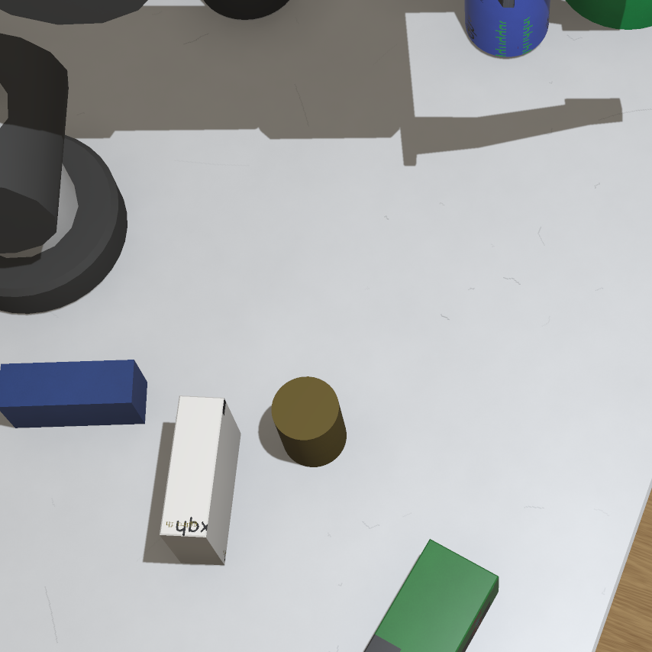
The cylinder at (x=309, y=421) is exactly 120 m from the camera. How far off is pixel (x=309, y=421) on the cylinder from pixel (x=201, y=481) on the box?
0.075 m
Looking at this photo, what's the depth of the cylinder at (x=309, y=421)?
120 m can't be right. It looks like about 0.908 m.
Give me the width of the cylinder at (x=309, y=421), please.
0.039 m
